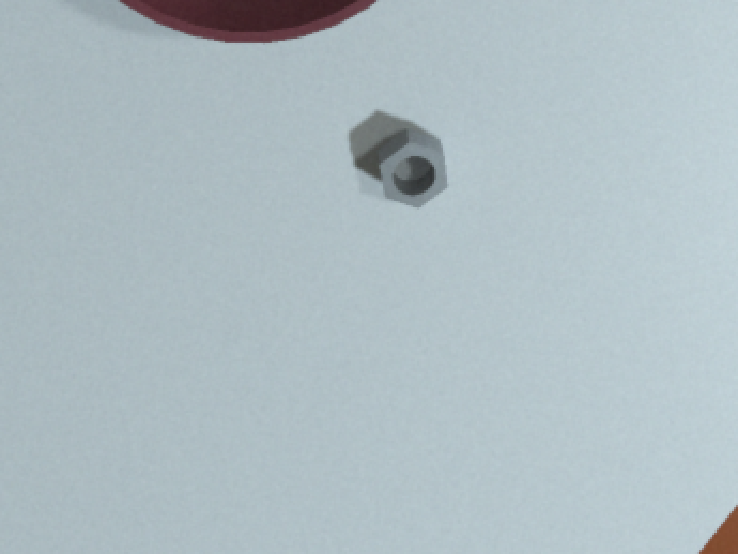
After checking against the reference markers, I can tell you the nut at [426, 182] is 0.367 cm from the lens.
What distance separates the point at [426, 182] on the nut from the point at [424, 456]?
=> Approximately 0.113 m.
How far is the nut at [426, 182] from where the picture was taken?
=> It looks closer to 0.367 m, so I'd double-check that 0.367 cm.
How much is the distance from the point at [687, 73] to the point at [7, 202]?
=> I get 0.209 m.
